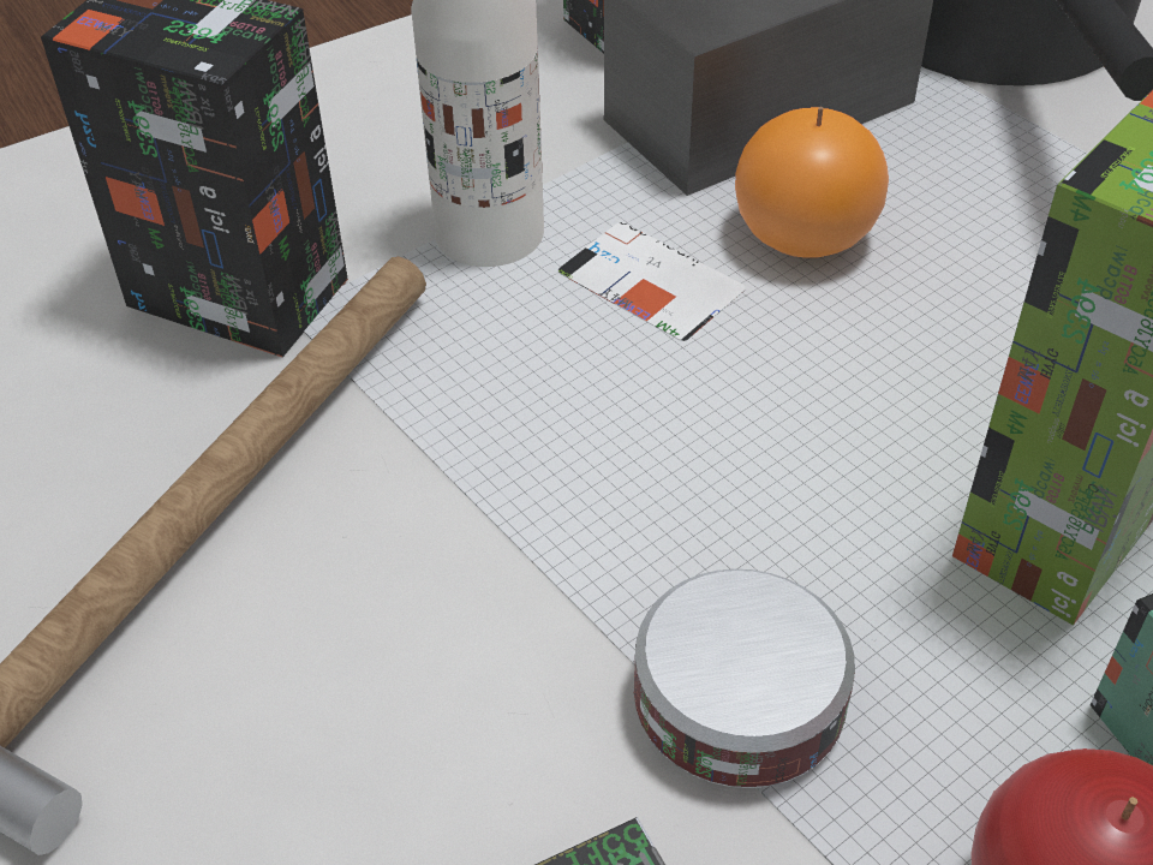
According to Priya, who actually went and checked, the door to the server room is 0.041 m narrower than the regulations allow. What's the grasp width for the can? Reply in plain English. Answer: The can measures 0.082 m across.
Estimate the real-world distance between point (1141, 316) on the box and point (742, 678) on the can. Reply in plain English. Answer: The direct distance between point (1141, 316) on the box and point (742, 678) on the can works out to 0.194 m.
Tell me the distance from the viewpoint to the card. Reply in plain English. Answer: The camera is separated from the card by 0.767 m.
